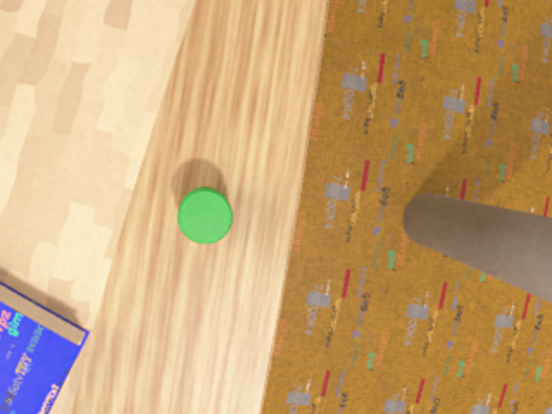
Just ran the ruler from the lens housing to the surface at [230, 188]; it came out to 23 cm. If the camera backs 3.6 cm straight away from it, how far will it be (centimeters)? 26.6
